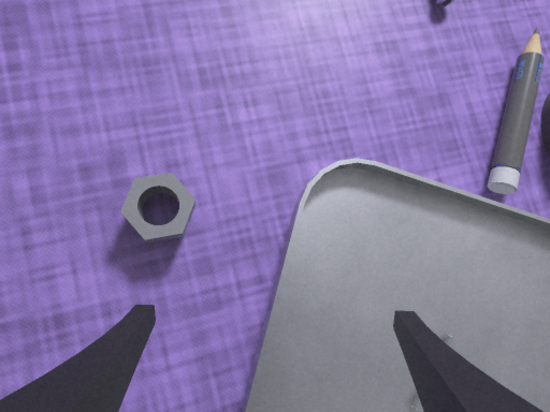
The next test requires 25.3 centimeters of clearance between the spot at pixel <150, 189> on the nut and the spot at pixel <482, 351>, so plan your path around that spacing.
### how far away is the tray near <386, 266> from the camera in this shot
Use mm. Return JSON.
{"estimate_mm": 234}

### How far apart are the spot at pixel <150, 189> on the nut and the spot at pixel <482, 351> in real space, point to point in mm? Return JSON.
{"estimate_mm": 211}

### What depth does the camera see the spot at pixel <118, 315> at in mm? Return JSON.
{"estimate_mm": 205}

